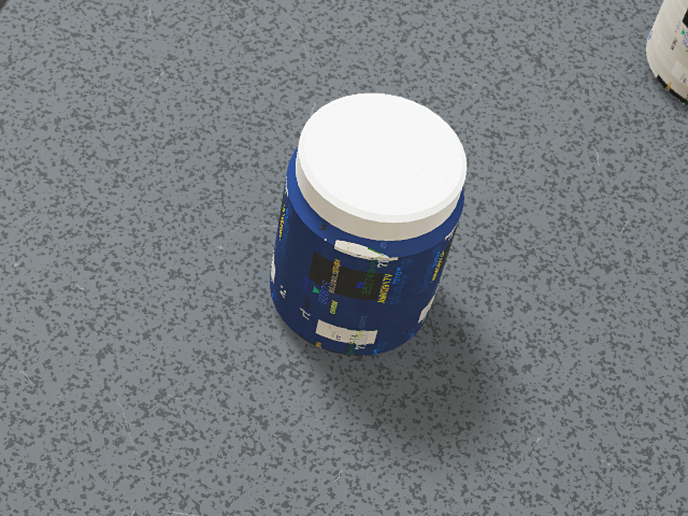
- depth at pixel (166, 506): 0.54 m.
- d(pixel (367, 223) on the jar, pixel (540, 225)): 0.154 m.
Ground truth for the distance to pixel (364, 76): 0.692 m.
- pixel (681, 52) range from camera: 0.688 m.
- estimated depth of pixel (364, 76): 0.692 m.
